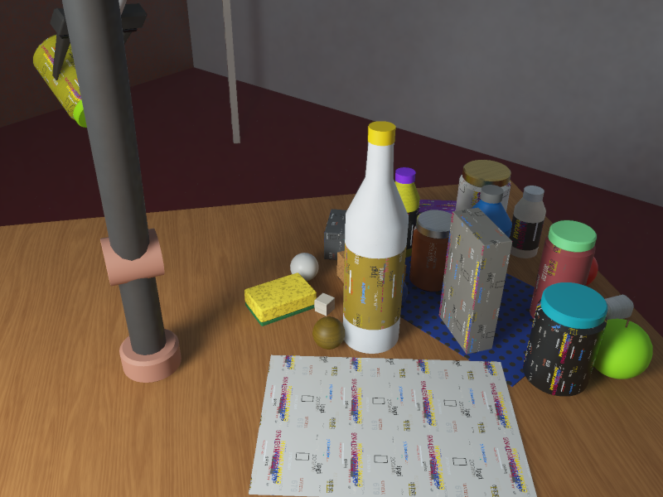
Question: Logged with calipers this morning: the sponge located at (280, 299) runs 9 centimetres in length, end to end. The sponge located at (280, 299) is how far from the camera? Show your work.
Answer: Physical size ≈ 9.0 cm (your figure)
Opposite edges: (248, 309), (311, 288)
Apparent size = sqrt((311 - 248)^2 + (309 - 288)^2) = 66 px
Focal length ≈ 650 px
Distance = focal length * physical size / apparent size = 650 * 9.0 / 66 = 88.6 cm
